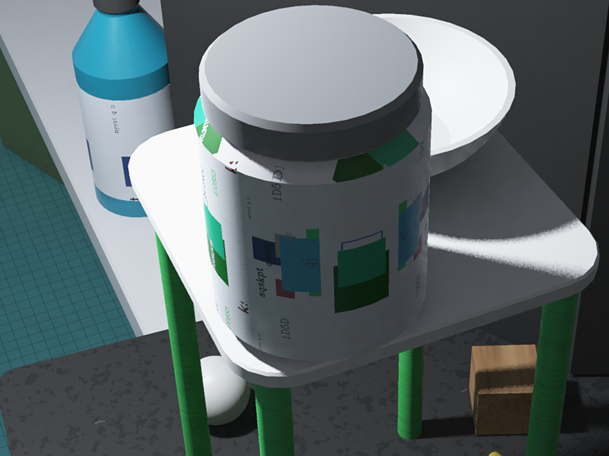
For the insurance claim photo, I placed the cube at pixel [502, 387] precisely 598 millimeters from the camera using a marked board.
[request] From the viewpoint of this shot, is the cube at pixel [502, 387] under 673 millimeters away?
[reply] yes
